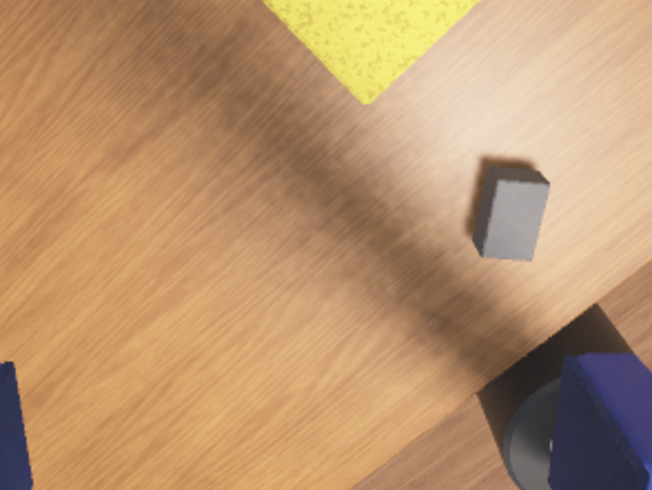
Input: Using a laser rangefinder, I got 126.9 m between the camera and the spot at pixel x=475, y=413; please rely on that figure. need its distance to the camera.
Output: I think there's been a mix-up: it looks like 126.9 cm, not 126.9 m.
